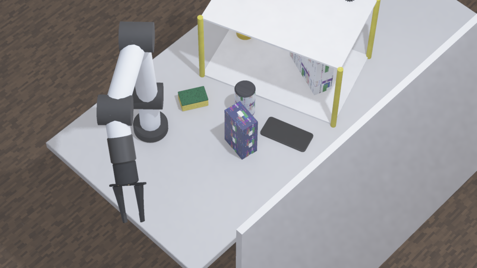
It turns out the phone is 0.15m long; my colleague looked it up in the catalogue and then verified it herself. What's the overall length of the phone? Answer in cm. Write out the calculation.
Actual size ≈ 15.0 cm (from the question)
No estimate is needed, so the answer is 15.0 cm.
